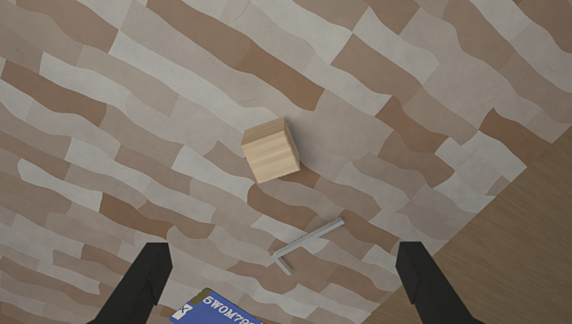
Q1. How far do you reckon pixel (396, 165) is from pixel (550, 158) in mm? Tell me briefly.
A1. 1251 mm or so.

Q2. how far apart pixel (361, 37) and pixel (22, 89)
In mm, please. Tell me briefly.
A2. Just about 201 mm.

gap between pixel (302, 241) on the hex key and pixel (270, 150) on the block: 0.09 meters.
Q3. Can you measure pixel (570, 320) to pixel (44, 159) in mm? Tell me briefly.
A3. 2112 mm

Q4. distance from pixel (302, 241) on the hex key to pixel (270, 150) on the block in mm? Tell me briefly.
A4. Straight line: 90 mm.

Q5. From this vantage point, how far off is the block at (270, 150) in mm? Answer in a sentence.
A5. That's 187 mm.

